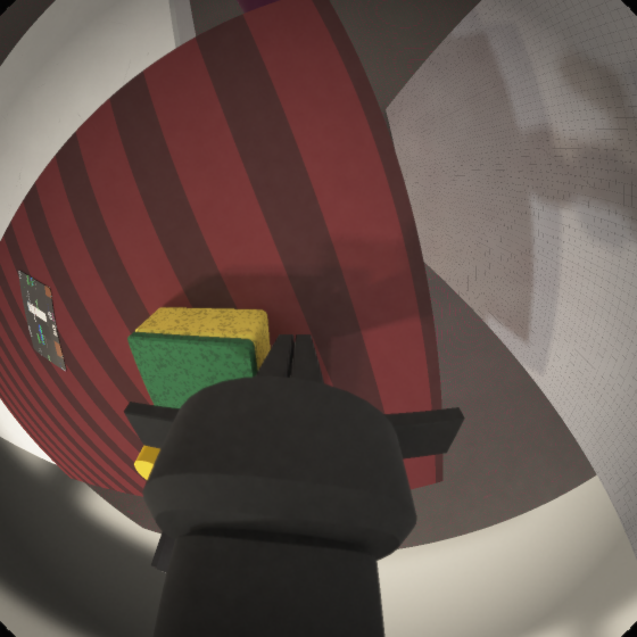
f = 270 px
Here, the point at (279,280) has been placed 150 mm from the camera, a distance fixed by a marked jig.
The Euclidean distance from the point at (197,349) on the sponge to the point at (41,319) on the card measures 221 mm.
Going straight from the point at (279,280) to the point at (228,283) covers 31 mm.
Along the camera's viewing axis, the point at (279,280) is 150 mm out.
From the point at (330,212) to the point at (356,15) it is 1411 mm.
